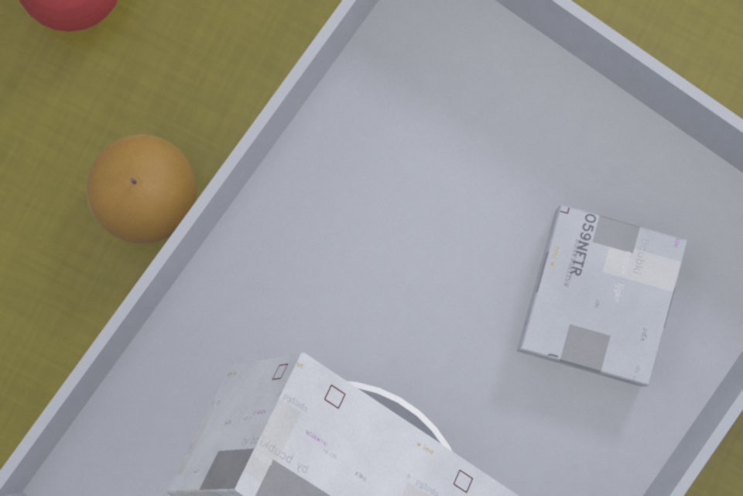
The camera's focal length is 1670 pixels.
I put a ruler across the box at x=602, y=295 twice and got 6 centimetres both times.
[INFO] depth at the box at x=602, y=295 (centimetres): 74
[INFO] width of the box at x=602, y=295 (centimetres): 6
